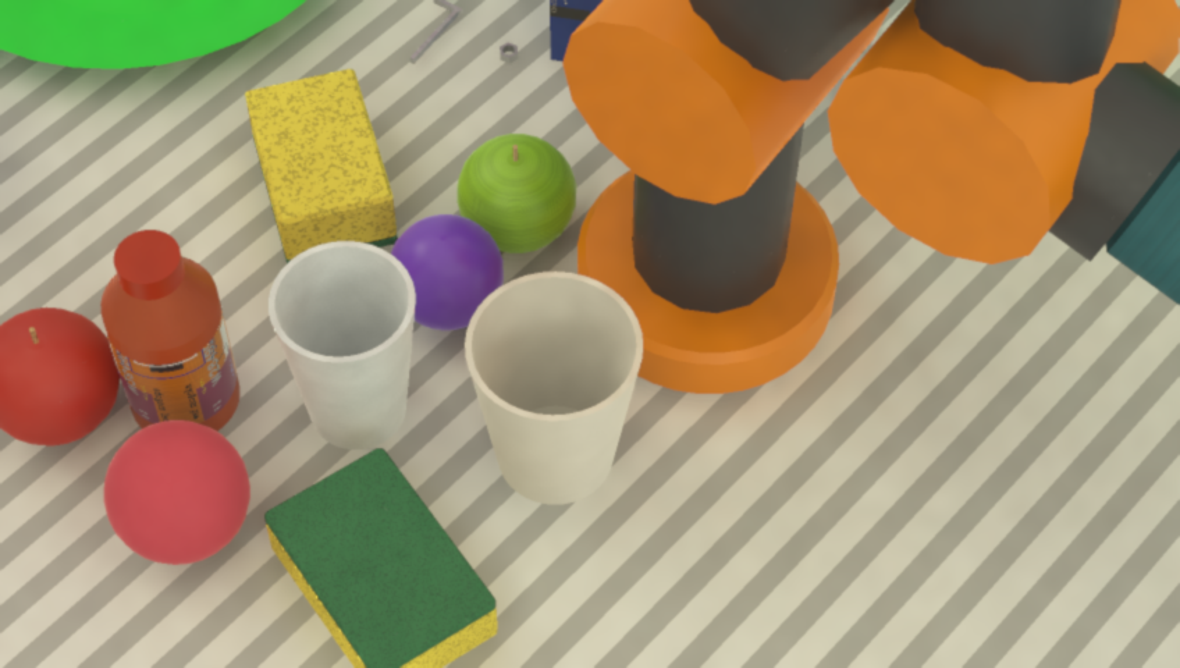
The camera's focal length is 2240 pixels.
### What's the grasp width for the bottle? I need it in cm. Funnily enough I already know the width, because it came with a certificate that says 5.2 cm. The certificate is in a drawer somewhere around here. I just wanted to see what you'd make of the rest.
5.2 cm

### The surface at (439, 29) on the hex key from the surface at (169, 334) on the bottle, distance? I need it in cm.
29.3 cm

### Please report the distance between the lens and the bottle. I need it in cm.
102.3 cm

